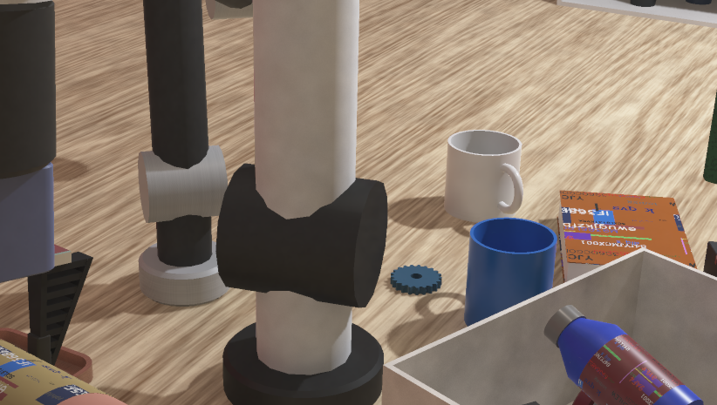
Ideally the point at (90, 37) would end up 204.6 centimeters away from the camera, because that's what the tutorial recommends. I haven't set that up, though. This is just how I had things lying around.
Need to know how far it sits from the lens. around 199.6 centimeters
